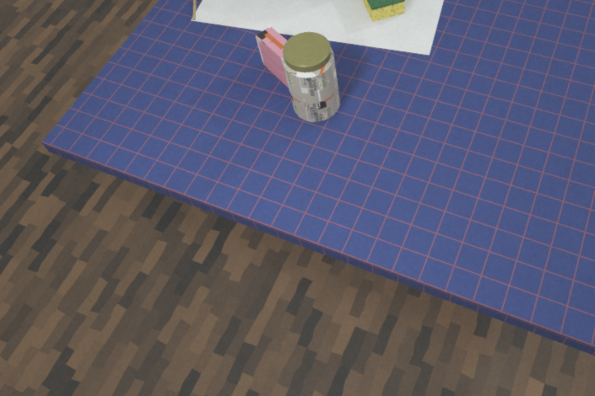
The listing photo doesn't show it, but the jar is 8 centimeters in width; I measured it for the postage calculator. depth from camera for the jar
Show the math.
Actual size = 8.0 cm (from the question)
Opposite edges: (287, 81), (335, 71)
Size in the image = sqrt((335 - 287)**2 + (81 - 71)**2) = 49 px
Focal length ~ 620 px
Distance from the camera = focal length * actual size / size in the image = 620 * 8.0 / 49 = 101.2 cm
